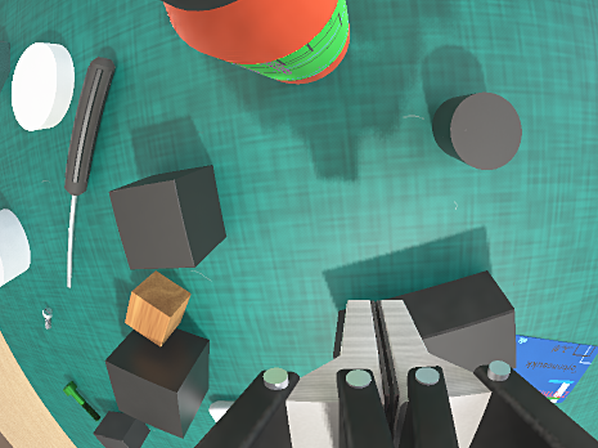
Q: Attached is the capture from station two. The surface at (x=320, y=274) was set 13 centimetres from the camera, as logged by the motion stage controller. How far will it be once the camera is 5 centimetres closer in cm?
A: 8 centimetres.
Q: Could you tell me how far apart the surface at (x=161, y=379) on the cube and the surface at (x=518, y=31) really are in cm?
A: 19.4 centimetres.
